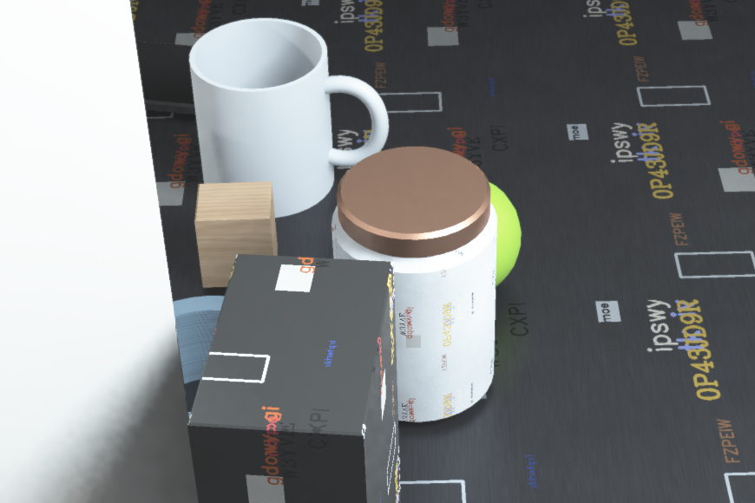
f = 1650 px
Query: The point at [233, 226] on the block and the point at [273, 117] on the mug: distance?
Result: 0.075 m
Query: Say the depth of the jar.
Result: 0.793 m
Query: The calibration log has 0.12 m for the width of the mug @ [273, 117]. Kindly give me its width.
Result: 0.12 m
